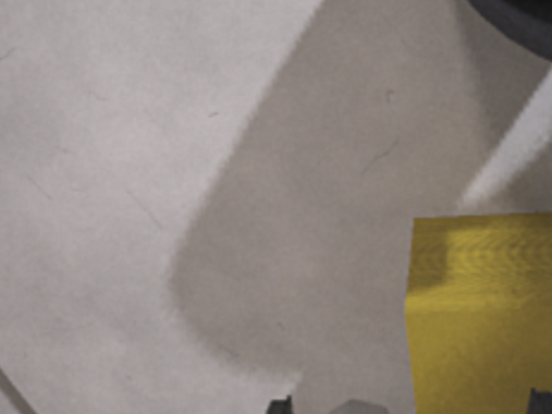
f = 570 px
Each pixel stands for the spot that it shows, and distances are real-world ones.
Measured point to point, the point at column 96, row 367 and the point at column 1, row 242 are 92 millimetres apart.
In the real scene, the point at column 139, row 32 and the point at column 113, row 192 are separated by 75 millimetres, point to point.
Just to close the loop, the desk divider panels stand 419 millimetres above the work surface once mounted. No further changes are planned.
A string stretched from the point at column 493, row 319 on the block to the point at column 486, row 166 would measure 64 millimetres.
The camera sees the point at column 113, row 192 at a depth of 251 millimetres.
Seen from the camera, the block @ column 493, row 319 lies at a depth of 164 millimetres.
